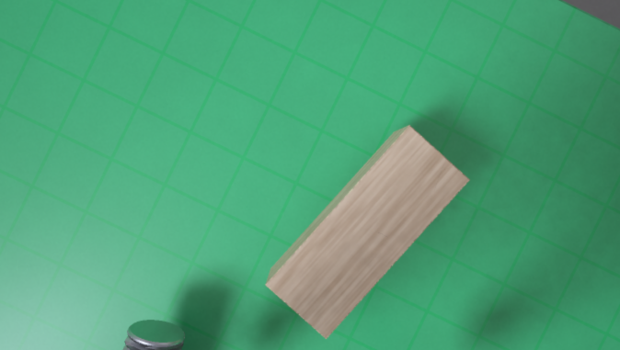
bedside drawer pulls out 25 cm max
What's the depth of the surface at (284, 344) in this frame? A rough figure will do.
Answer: Around 17 cm.
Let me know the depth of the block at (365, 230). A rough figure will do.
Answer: About 14 cm from the camera.
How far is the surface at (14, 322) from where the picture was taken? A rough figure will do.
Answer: Estimated at 17 cm.
